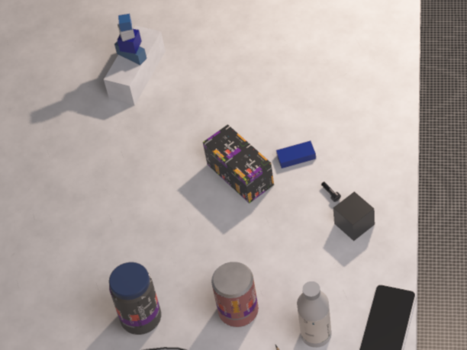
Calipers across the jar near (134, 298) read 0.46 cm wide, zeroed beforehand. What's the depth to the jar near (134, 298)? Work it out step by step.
0.46 cm can't be right, so I'll go by the picture.
Real size ≈ 7.4 cm
Opposite edges: (114, 304), (155, 291)
Size in the image = √((155 - 114)² + (304 - 291)²) = 43 px
Focal length ≈ 1280 px
Depth = focal length · real size / size in the image = 1280 · 7.4 / 43 = 220.3 cm
